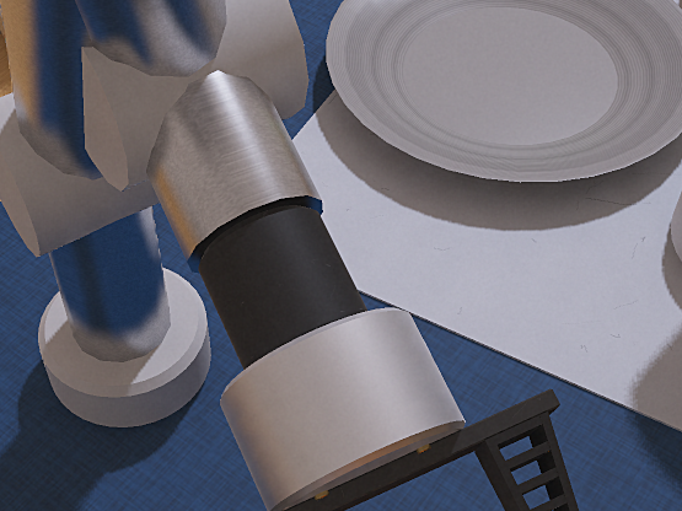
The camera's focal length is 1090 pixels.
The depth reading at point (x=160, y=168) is 35.4 centimeters.
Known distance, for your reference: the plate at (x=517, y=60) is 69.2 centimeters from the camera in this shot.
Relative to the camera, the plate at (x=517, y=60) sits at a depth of 69.2 centimeters.
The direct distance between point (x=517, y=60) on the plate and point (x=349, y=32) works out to 10.6 centimeters.
